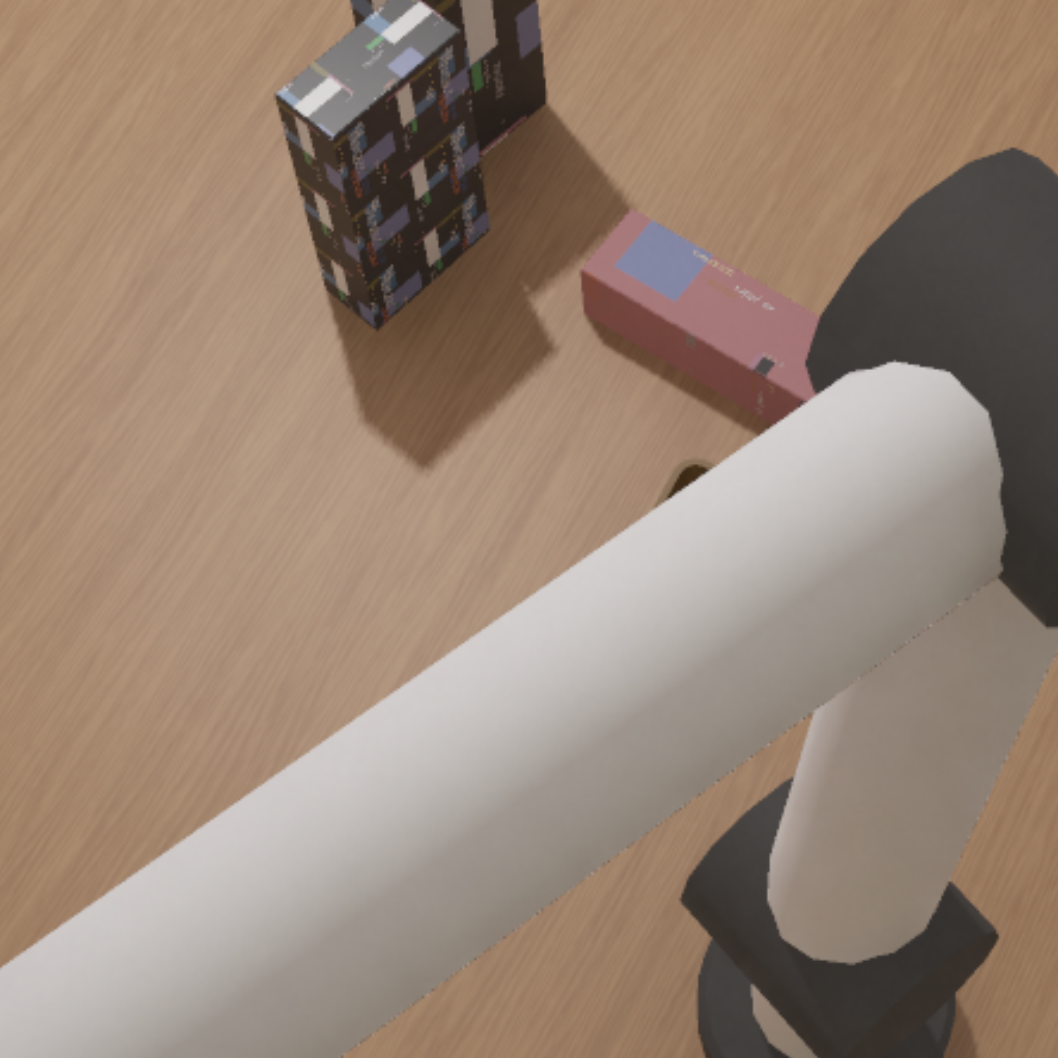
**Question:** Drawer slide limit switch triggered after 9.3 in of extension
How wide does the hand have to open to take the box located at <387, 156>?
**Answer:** About 3.7 in

